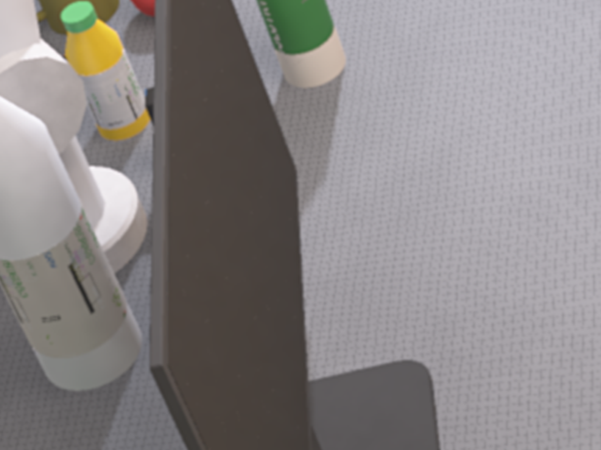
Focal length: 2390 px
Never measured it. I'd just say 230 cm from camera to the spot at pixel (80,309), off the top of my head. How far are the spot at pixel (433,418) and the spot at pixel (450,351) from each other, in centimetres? 8 cm
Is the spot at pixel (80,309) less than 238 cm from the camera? yes
